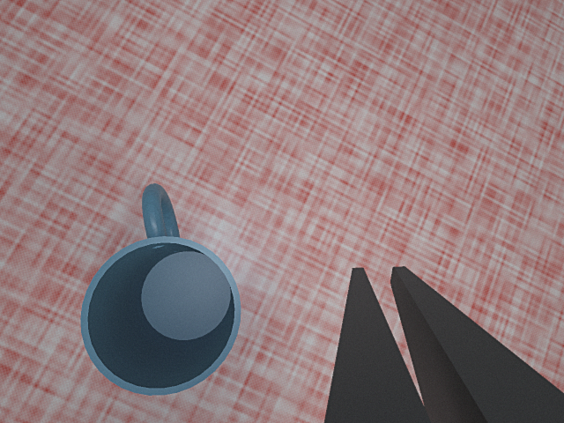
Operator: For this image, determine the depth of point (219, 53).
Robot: 30.7cm
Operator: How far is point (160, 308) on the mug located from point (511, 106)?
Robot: 36cm
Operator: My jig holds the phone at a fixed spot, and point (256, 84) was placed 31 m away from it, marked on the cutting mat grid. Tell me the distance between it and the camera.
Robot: It looks closer to 30.8cm, so I'd double-check that 31 m.
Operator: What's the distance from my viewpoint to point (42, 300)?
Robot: 25.9cm
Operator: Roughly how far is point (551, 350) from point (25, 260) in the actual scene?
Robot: 42.9cm
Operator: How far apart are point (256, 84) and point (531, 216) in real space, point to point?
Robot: 27.5cm
